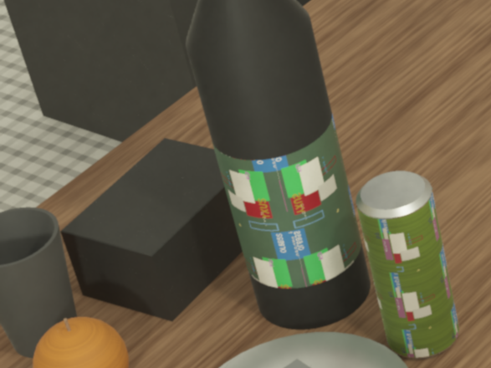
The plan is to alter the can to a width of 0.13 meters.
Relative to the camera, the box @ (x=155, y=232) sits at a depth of 1.37 meters.
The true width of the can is 0.05 meters.
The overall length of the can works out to 0.14 meters.
